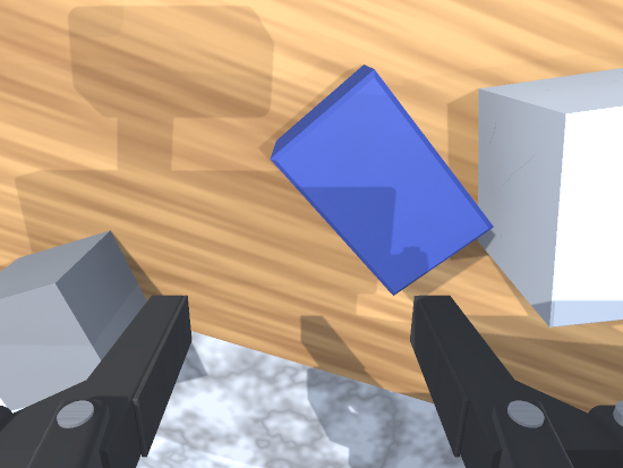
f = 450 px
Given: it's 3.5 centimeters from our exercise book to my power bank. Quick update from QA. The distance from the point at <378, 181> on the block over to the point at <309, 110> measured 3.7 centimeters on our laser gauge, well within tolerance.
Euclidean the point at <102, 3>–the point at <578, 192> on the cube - 13.8 centimeters
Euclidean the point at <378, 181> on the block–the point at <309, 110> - 3.7 centimeters
